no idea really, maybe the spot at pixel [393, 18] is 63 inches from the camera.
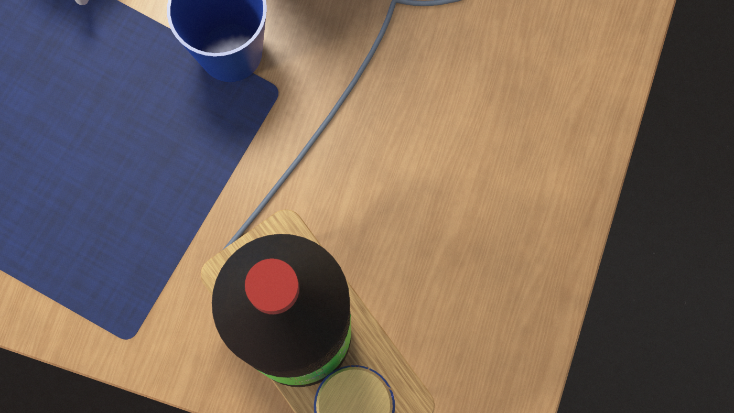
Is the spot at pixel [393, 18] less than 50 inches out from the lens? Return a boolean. true
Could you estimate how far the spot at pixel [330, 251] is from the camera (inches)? Looks like 40 inches.
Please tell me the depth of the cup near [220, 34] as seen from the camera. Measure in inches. That's 41 inches.
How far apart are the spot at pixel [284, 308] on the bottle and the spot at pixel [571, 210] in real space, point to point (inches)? Looks like 19 inches.
